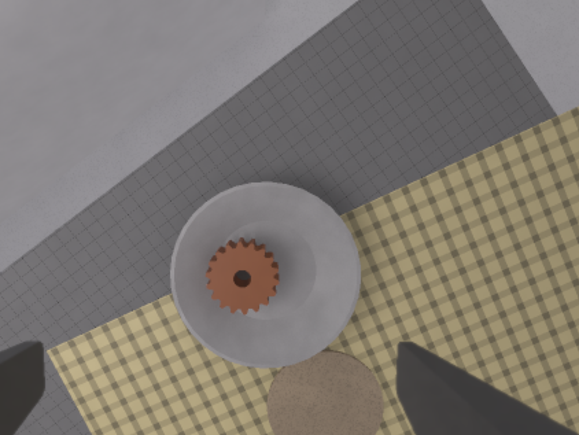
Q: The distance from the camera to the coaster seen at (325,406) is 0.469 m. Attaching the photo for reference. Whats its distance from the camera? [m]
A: 0.469 m
